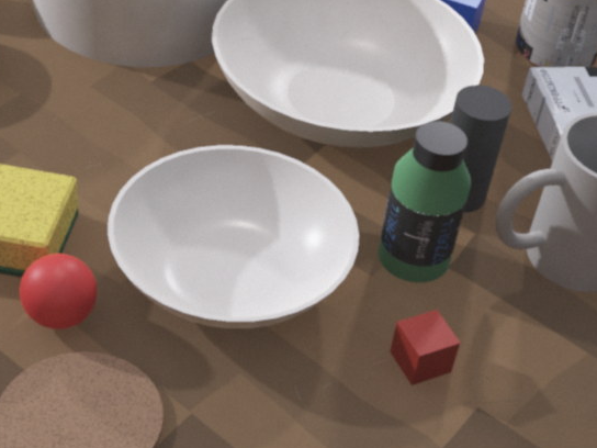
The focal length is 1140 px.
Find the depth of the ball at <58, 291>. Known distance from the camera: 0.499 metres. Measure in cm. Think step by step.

Depth ≈ 49.9 cm (from the question)
No estimate is needed, so the answer is 49.9 cm.
